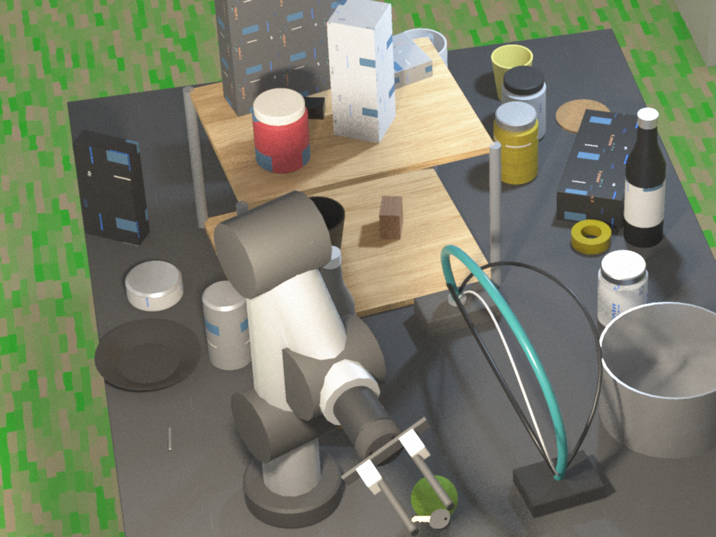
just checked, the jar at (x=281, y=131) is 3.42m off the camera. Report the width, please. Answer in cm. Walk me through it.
Depth ~ 342.0 cm (your figure)
Edge pixels: (253, 133), (308, 128)
Span in the image = sqrt((308 - 253)**2 + (133 - 128)**2) = 55 px
Focal length ~ 2430 px
Actual span = depth * span in the image / focal length = 342.0 * 55 / 2430 = 7.7 cm
